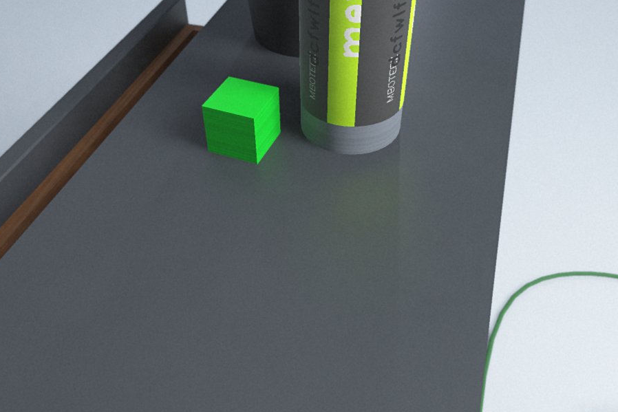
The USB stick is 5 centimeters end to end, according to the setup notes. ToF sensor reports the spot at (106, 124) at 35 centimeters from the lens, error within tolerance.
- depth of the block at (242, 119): 25 centimeters
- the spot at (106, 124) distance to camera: 35 centimeters
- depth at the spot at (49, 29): 121 centimeters
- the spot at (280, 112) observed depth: 29 centimeters
